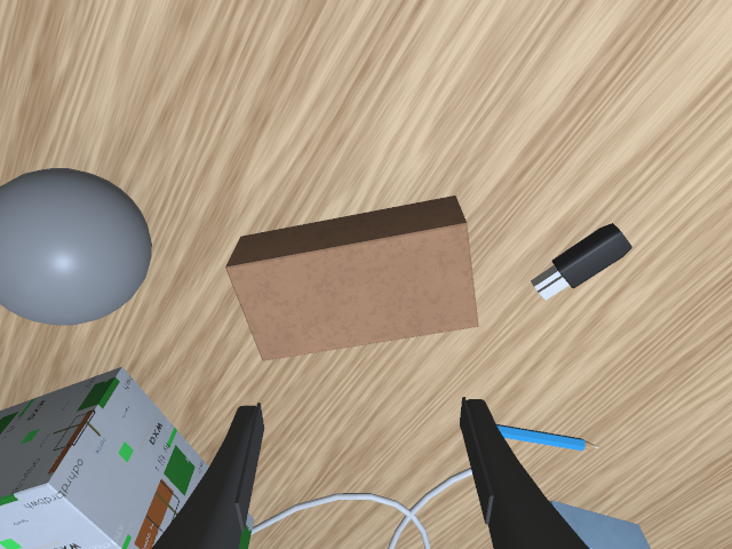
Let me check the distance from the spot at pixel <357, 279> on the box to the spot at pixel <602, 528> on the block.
28.8 cm
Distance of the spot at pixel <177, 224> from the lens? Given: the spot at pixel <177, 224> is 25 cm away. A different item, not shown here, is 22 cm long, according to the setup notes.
25 cm
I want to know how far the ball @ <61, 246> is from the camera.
18.8 cm
